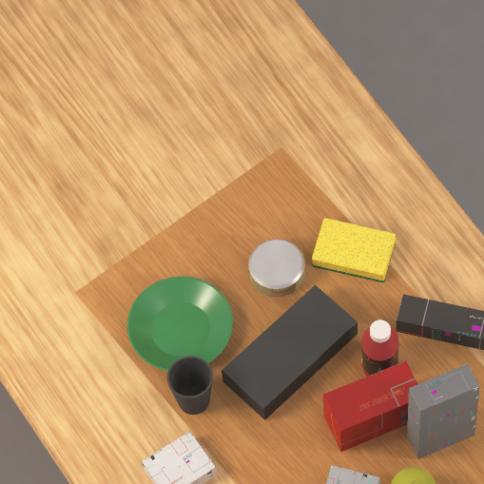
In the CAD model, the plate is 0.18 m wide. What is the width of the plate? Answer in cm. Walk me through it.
Real size = 18.0 cm (given)
So the width is 18.0 cm.
